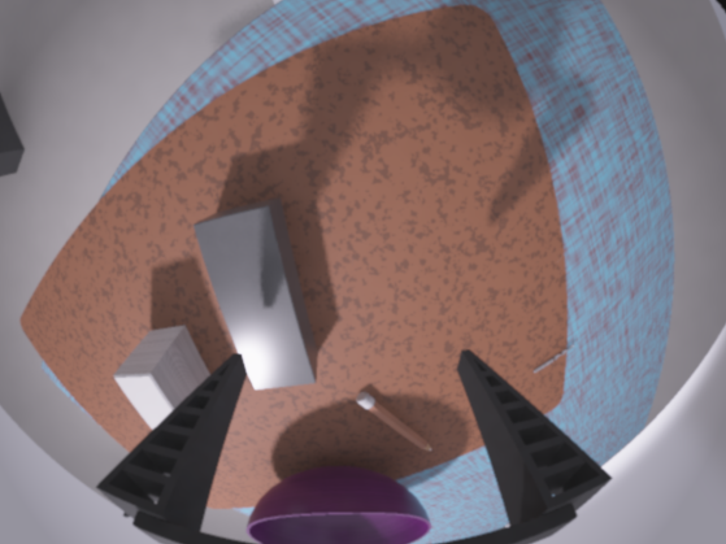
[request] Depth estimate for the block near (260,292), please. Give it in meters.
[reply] about 0.147 metres
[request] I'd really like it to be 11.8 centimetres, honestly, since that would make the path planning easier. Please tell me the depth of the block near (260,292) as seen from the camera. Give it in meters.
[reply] about 0.147 metres
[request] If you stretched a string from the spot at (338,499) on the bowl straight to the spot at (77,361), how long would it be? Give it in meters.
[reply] about 0.305 metres
